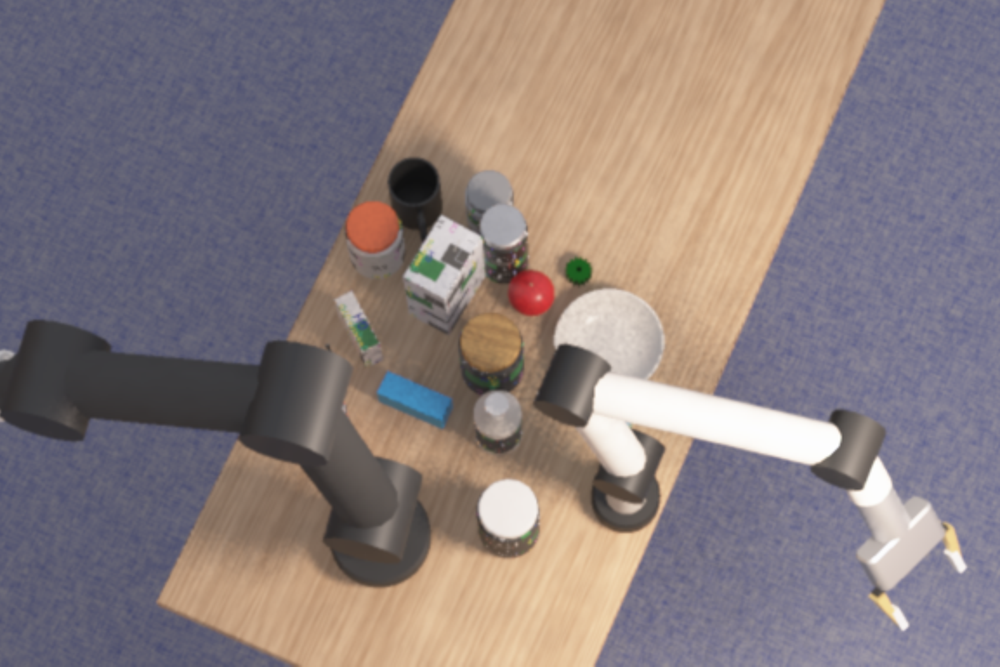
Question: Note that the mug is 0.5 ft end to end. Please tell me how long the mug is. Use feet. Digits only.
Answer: 0.5

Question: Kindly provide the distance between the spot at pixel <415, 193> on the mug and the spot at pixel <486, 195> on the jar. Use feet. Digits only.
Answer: 0.6

